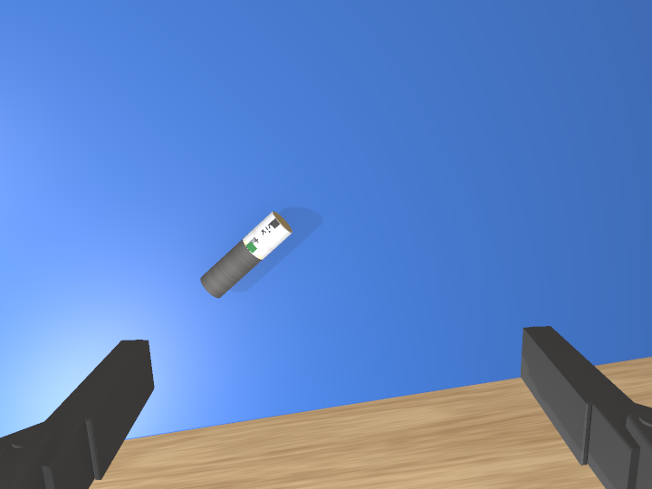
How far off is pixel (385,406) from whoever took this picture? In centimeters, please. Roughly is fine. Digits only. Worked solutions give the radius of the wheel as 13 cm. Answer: 69
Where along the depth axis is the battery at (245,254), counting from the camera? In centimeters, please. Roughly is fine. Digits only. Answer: 36
